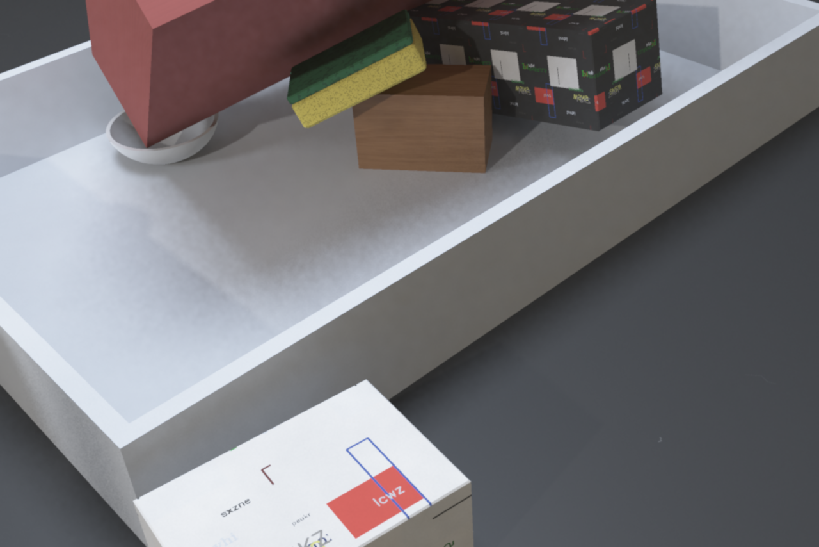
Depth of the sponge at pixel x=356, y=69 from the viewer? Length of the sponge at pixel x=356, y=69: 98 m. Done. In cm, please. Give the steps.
98 m can't be right, so I'll go by the picture.
True span: about 9.8 cm
Edges: (290, 103), (419, 36)
Span in pixels = sqrt((419 - 290)^2 + (103 - 36)^2) = 145 px
Focal length: about 1030 px
Distance = focal length * true span / span in pixels = 1030 * 9.8 / 145 = 69.6 cm
